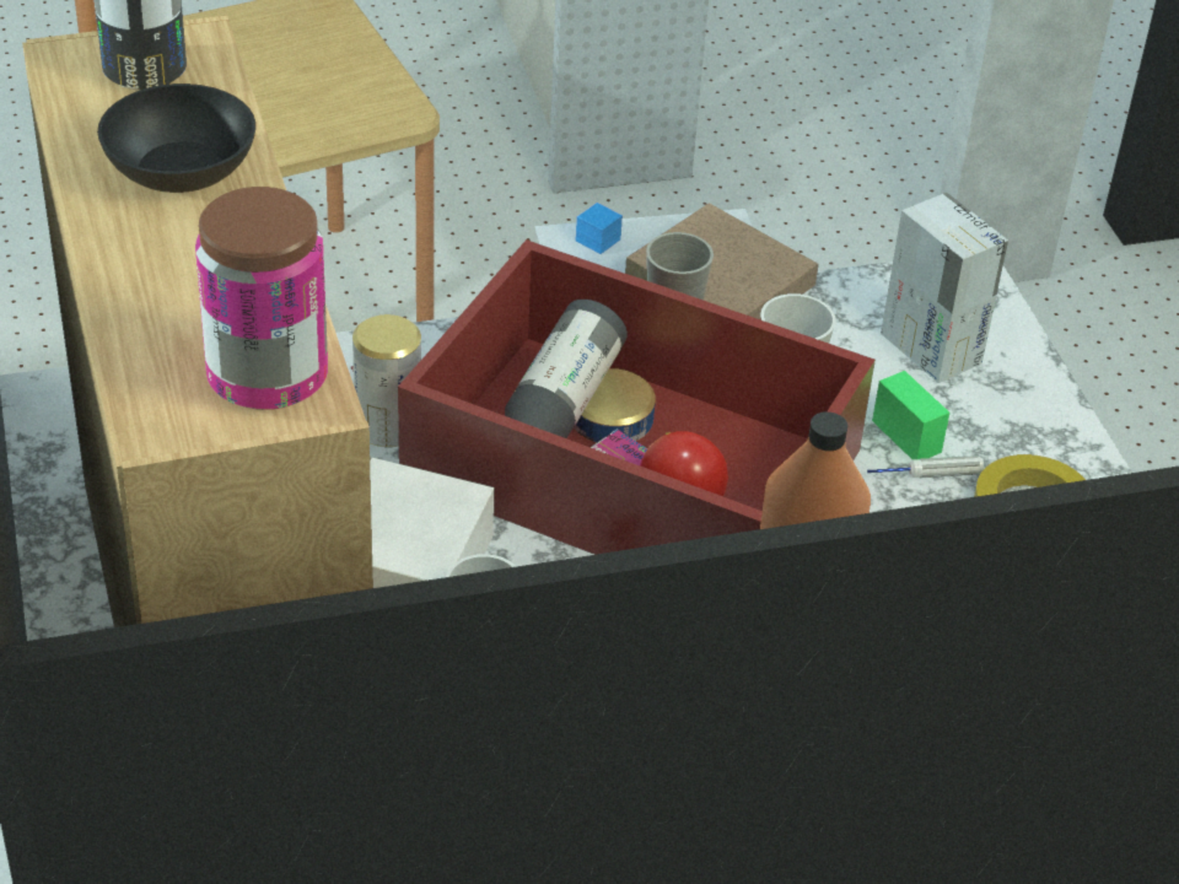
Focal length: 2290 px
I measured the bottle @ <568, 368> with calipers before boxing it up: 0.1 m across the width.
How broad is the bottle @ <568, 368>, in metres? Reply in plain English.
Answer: Measured across, the bottle @ <568, 368> comes to 0.1 m.
